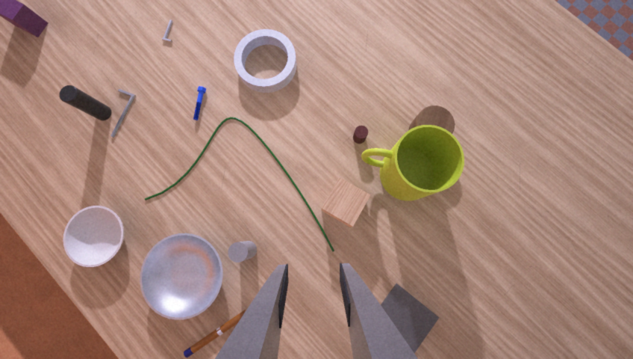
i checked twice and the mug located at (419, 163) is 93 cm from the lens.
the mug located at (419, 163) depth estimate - 93 cm
